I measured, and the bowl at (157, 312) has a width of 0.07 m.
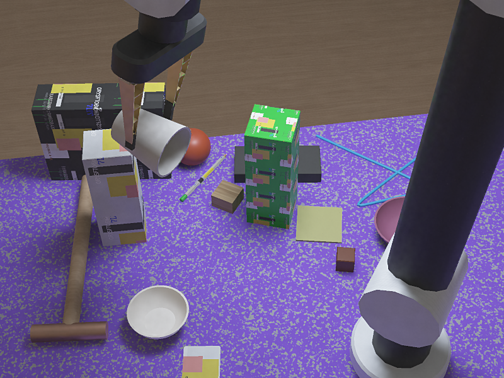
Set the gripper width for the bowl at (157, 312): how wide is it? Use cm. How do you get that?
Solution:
True span ≈ 7.0 cm, as given
There's nothing to calculate: the width is 7.0 cm.
